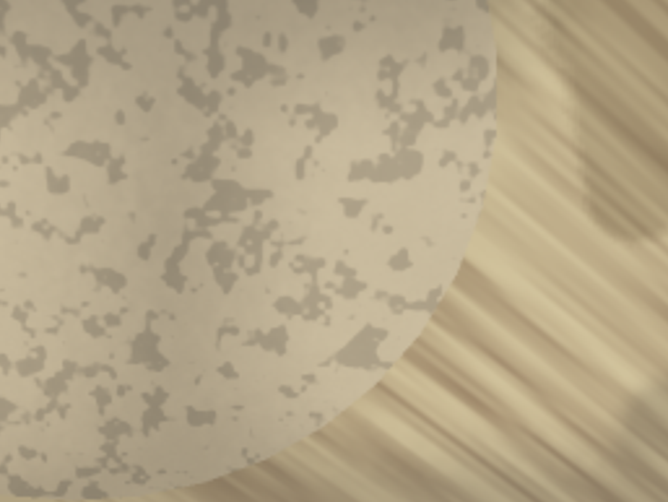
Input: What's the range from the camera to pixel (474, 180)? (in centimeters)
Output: ~13.1 cm
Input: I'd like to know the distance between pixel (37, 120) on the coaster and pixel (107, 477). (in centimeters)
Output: ~4.8 cm
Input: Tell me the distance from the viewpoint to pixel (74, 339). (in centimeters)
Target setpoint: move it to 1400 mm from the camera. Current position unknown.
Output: ~13.8 cm
